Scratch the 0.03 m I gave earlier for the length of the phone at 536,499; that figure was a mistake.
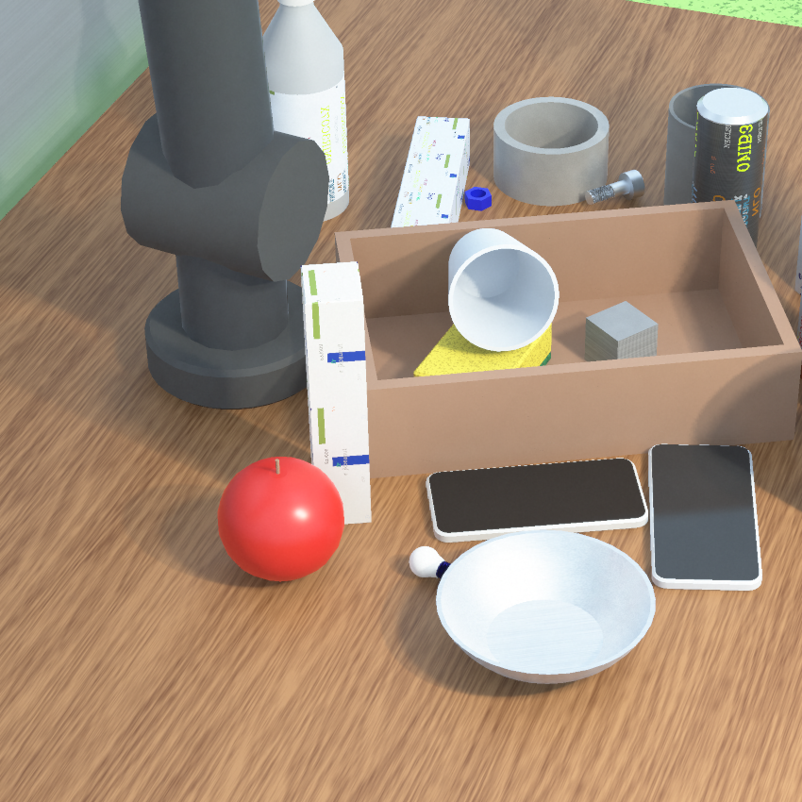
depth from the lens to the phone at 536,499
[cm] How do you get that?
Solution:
Actual size ≈ 14.3 cm
Opposite edges: (430, 508), (641, 492)
Size in pixels = sqrt((641 - 430)^2 + (508 - 492)^2) = 212 px
Focal length ≈ 2370 px
Depth = focal length * actual size / size in pixels = 2370 * 14.3 / 212 = 159.9 cm
